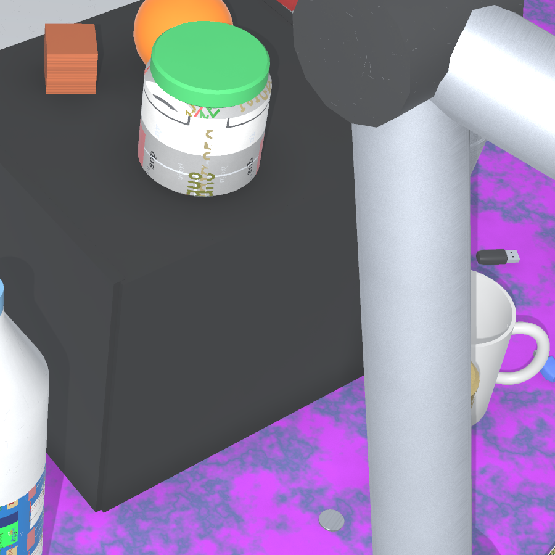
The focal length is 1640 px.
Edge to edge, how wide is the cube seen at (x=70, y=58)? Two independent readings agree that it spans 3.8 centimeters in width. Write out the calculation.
Actual size = 3.8 cm (your figure)
Answer: 3.8 cm
